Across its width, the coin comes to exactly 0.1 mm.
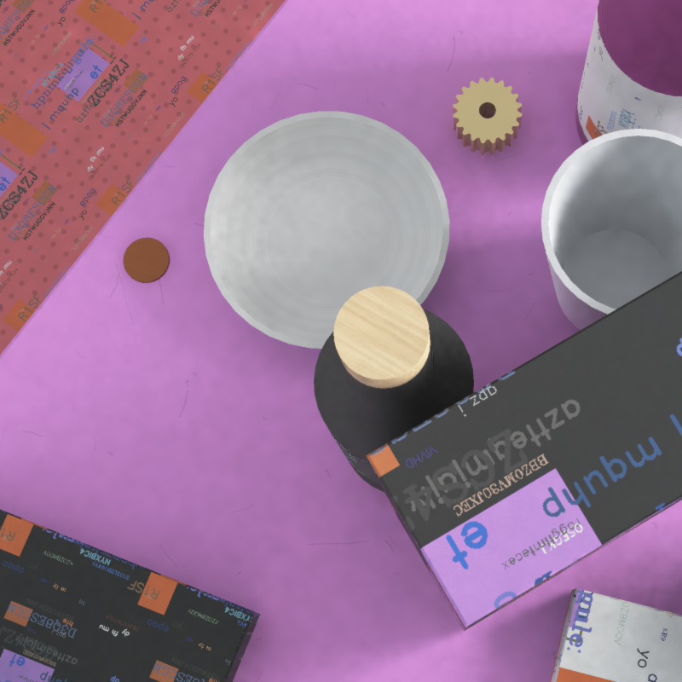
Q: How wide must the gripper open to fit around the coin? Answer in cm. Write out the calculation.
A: 0.1 mm can't be right, so I'll go by the picture.
Depth ≈ 72.1 cm
Edges: (124, 260), (169, 260)
Size in pixels = 169 − 124 = 45 px
Focal length ≈ 1530 px
Actual size = depth × size in pixels ÷ focal length = 72.1 × 45 ÷ 1530 = 2.1 cm
